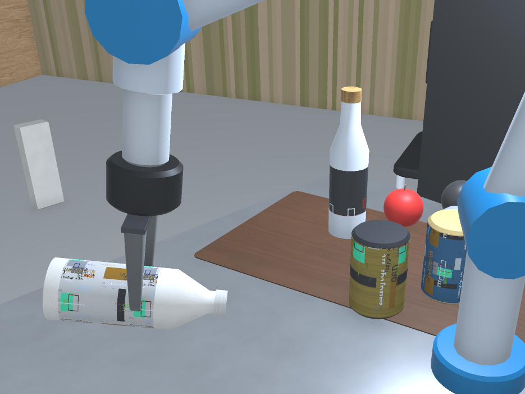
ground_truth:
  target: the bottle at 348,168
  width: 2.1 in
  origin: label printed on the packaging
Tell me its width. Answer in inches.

2.1 in

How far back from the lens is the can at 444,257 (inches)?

29.6 in

